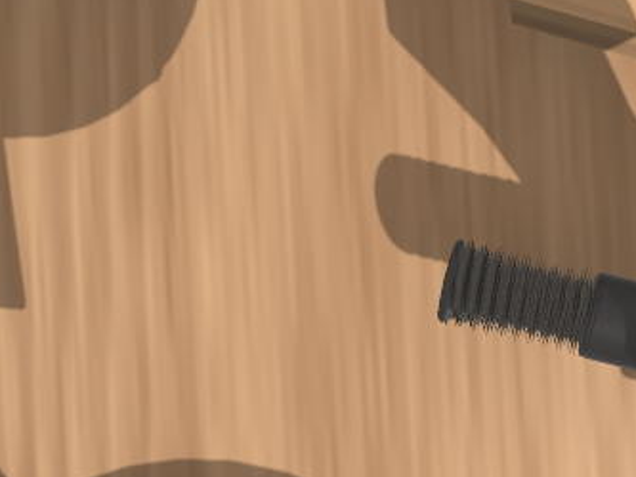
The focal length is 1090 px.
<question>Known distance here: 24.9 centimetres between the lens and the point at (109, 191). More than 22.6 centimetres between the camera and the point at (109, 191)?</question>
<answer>Yep.</answer>
